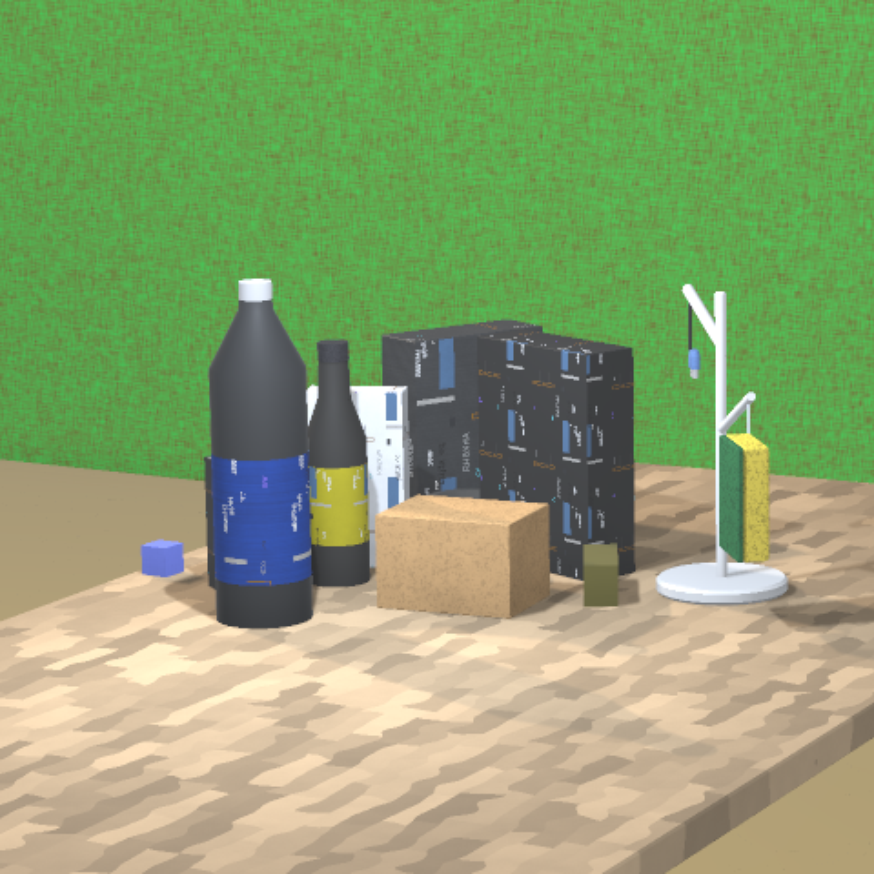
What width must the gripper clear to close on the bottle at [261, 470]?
Just about 0.09 m.
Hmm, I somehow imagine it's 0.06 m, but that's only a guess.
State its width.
0.09 m
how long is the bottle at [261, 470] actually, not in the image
I make the bottle at [261, 470] about 0.31 m.
